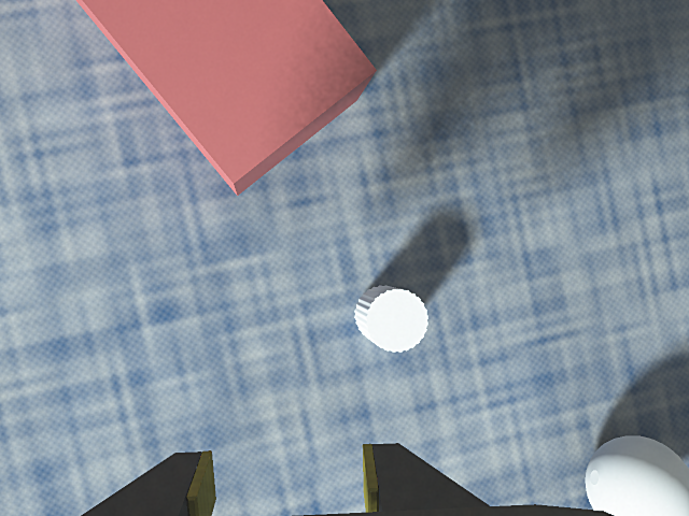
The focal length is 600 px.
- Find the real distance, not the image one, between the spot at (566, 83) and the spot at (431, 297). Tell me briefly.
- roughly 8.5cm
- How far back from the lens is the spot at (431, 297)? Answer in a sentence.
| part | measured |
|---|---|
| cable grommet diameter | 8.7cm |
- The spot at (431, 297) sits about 19.6cm away.
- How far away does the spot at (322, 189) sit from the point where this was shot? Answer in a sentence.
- That's 19.1cm.
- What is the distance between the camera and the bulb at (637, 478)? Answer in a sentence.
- The depth is 17.7cm.
